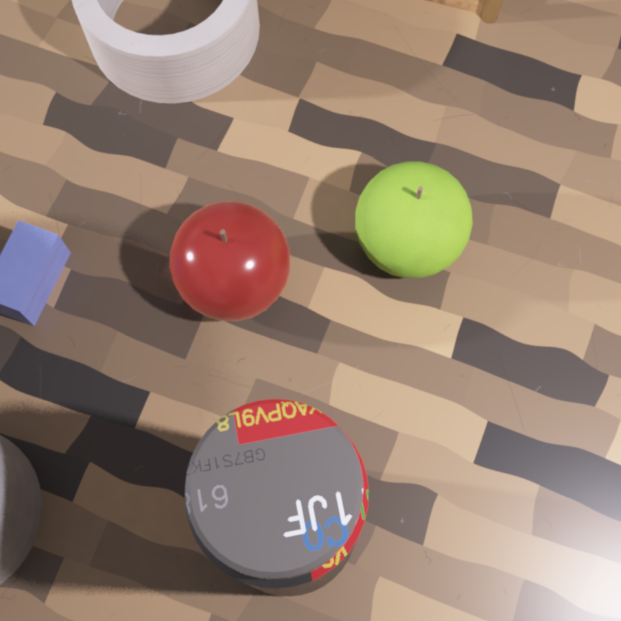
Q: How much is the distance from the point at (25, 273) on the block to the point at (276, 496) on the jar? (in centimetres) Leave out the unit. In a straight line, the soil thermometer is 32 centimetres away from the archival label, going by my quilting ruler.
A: 22.9
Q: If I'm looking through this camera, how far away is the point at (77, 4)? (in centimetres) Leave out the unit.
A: 51.3
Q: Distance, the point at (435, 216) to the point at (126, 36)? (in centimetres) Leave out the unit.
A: 19.5
